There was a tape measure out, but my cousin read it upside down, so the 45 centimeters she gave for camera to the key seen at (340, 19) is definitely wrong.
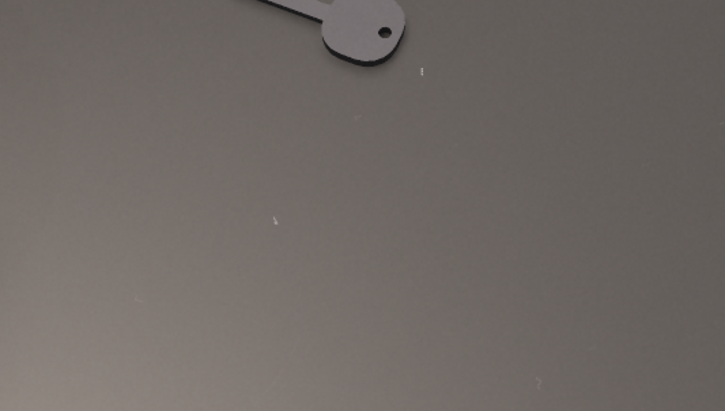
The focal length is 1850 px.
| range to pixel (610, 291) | 51.8 centimeters |
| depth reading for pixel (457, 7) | 55.8 centimeters |
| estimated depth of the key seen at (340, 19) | 55.3 centimeters |
